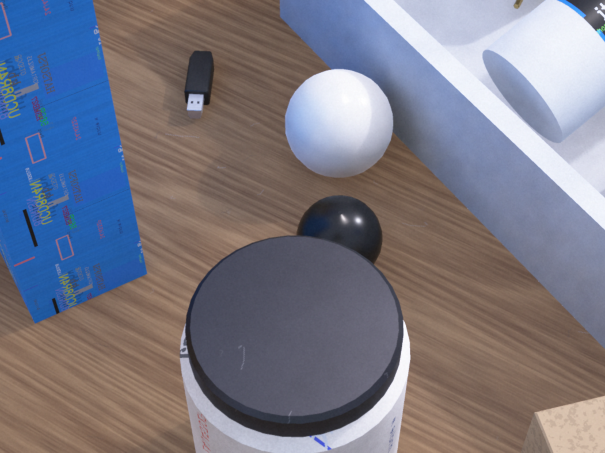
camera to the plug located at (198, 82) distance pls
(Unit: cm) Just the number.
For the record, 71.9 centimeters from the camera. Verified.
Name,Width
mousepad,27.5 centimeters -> 71.9
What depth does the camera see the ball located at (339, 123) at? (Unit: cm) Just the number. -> 64.6
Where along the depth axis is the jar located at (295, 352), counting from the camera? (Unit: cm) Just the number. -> 47.2
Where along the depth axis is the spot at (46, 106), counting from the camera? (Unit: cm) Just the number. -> 52
